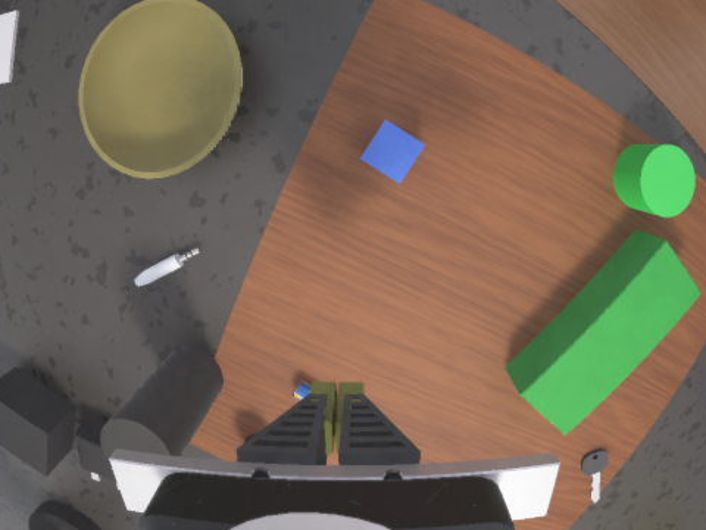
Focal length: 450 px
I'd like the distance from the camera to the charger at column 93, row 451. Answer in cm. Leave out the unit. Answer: 25
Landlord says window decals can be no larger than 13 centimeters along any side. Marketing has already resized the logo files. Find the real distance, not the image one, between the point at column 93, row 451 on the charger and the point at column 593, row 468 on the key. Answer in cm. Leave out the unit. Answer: 33.7
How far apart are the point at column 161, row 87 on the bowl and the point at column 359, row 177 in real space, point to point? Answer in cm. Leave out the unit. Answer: 11.6
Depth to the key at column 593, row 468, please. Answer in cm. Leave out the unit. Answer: 25.8
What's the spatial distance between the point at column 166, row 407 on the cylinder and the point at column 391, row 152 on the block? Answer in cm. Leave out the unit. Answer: 15.7
